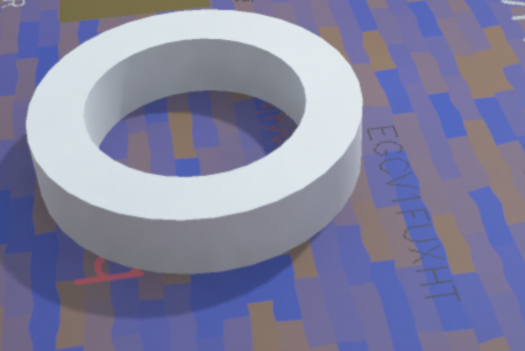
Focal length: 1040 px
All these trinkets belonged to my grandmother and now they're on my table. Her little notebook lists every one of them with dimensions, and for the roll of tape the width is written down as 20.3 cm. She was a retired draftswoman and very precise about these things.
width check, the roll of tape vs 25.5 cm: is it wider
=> No.
